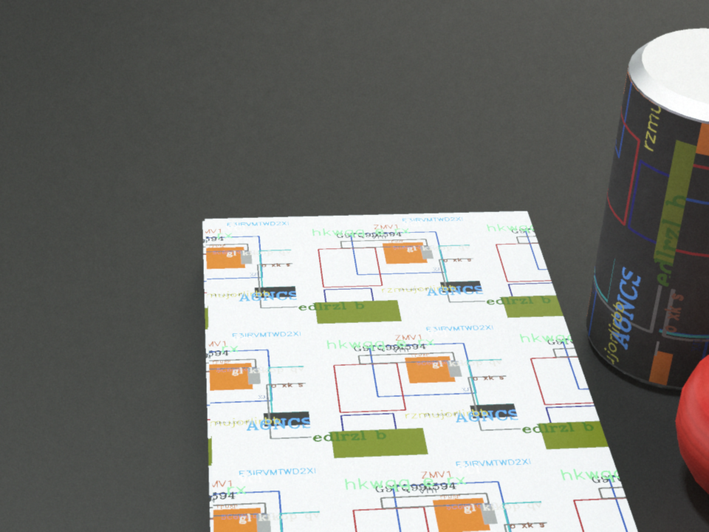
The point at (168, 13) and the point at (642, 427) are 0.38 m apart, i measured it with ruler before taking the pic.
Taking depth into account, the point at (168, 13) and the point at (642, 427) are 0.38 m apart.
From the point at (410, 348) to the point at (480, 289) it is 0.05 m.
